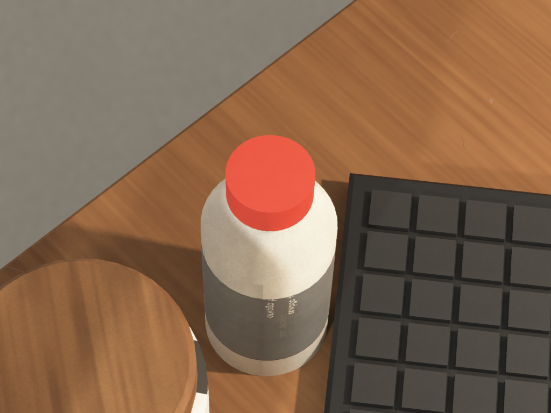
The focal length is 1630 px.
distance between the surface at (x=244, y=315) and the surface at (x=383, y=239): 8.1 cm.
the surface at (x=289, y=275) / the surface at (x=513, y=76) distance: 18.9 cm.
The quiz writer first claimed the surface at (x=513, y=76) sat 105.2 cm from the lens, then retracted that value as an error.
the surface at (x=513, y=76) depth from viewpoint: 70 cm.
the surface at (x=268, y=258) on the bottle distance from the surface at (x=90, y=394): 9.7 cm.
